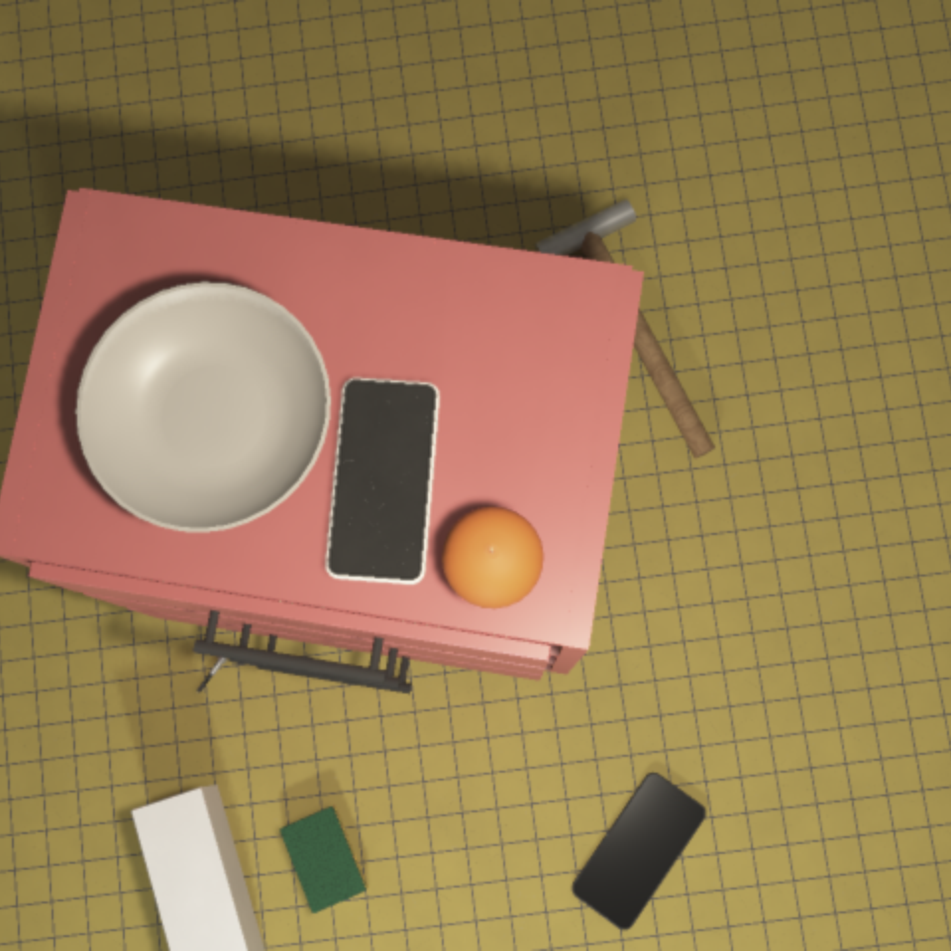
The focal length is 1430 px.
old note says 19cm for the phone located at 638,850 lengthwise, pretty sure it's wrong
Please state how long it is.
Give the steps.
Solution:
Distance: about 143.0 cm
Opposite edges: (596, 913), (681, 788)
Size in the image = sqrt((681 - 596)^2 + (913 - 788)^2) = 151 px
Real size = distance * size in the image / focal length = 143.0 * 151 / 1430 = 15.1 cm
